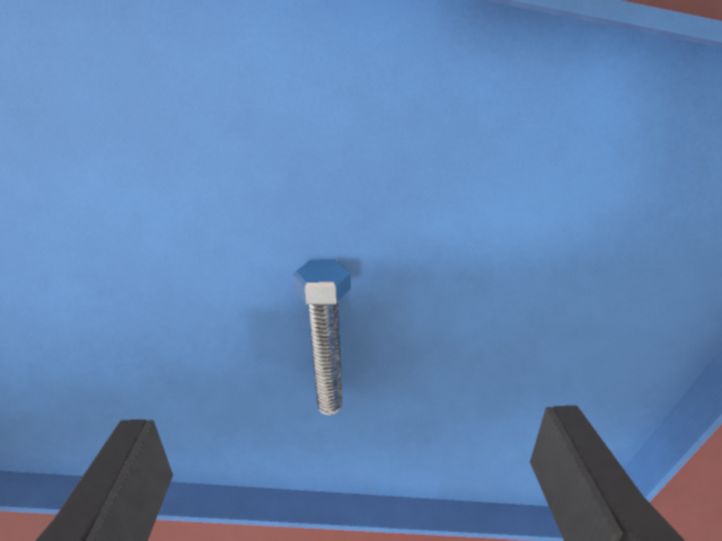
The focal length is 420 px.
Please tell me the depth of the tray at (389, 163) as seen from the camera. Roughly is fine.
Somewhere near 12 centimetres.
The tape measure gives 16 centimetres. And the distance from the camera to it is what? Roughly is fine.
It's 16 centimetres away.
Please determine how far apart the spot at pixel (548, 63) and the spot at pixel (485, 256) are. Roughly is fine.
I get 8 centimetres.
